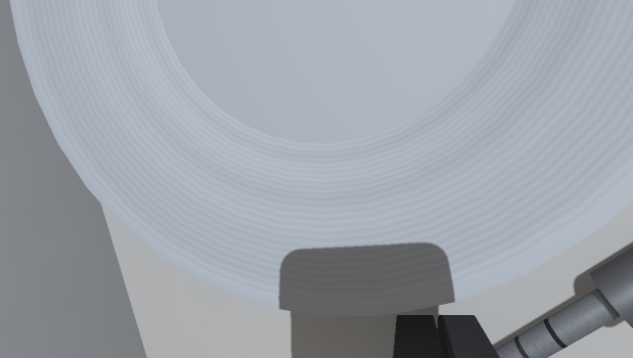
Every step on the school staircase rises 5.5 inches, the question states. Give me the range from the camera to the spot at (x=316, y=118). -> 4.4 inches
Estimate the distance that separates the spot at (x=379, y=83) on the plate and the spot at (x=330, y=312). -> 2.1 inches
